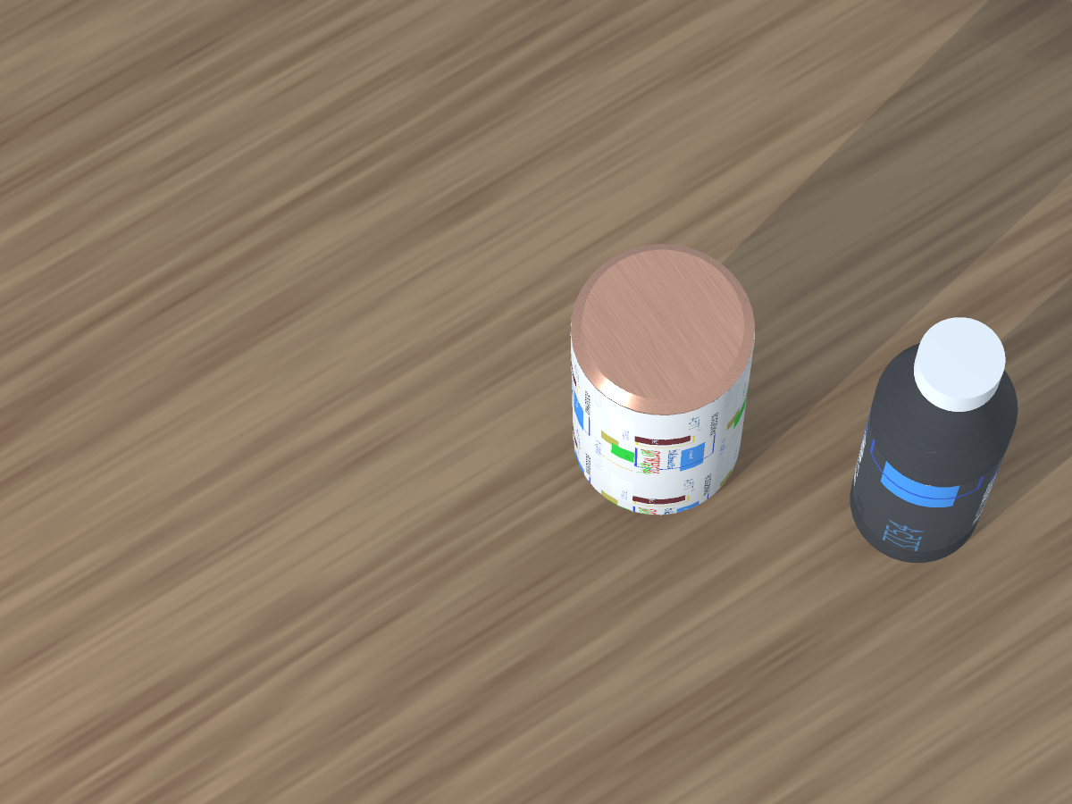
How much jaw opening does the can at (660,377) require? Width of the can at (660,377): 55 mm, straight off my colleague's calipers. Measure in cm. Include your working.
Physical span = 5.5 cm (your figure)
No estimate is needed, so the answer is 5.5 cm.
